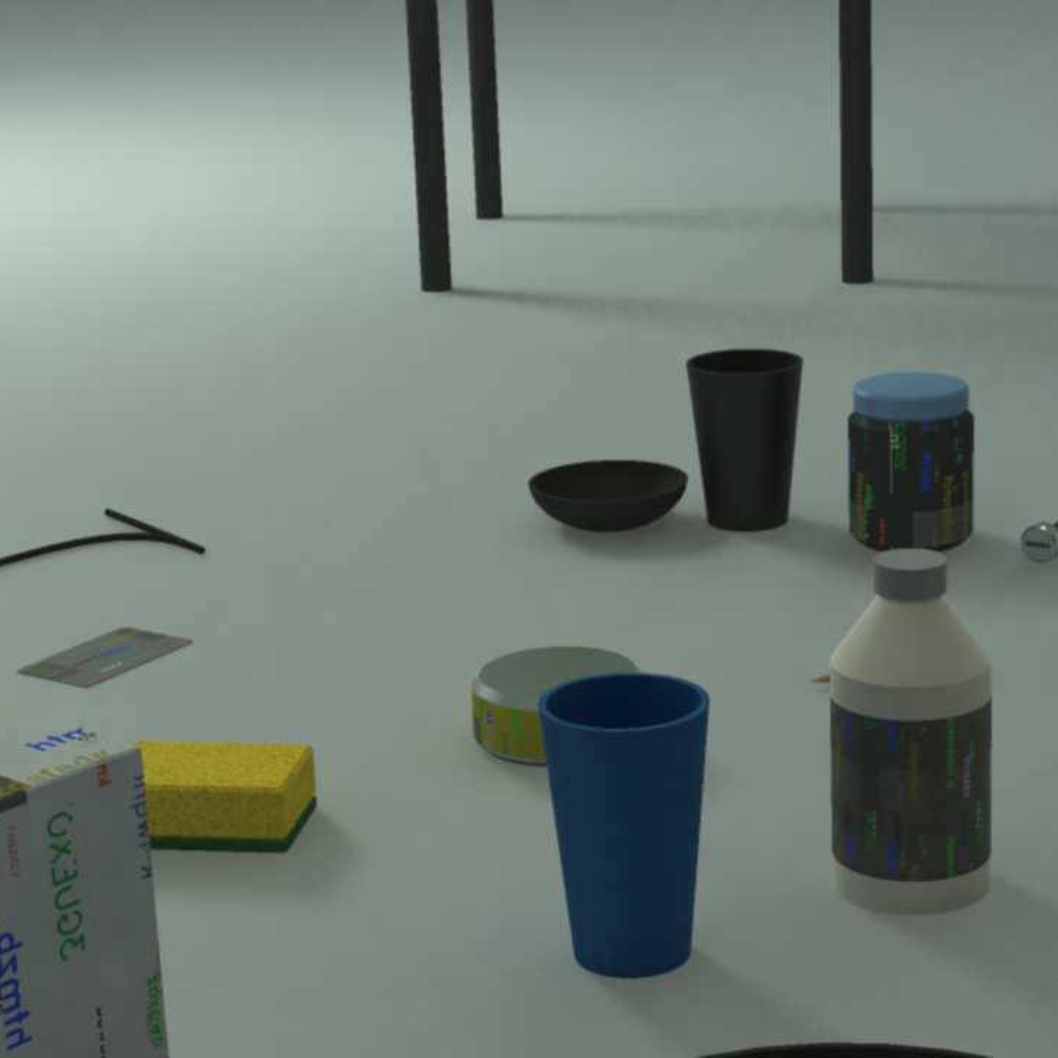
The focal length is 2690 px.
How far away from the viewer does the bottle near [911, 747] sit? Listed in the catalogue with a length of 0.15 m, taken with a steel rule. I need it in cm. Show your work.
Actual span = 15.0 cm (as stated)
Edge pixels: (911, 548), (911, 914)
Span in pixels = 914 - 548 = 366 px
Depth = focal length * actual span / span in pixels = 2690 * 15.0 / 366 = 110.2 cm
